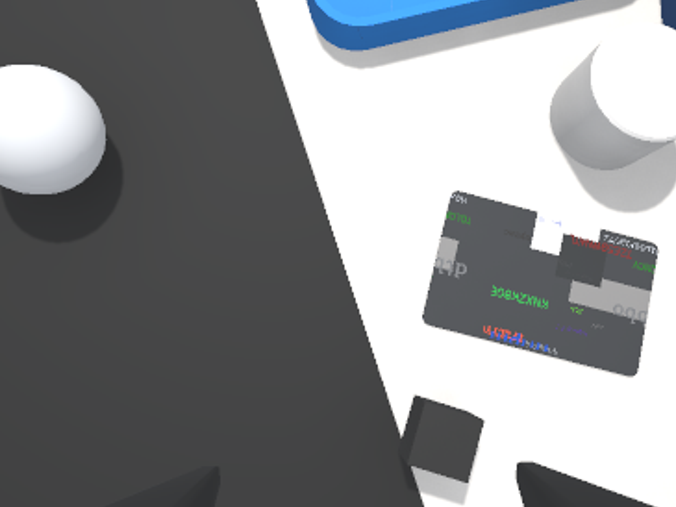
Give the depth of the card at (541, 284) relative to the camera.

209 millimetres.

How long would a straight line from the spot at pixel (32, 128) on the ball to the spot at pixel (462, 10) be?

157 millimetres.

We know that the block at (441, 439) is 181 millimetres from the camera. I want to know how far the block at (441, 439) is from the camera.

181 millimetres.

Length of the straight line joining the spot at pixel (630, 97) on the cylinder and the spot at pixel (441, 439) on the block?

133 millimetres.

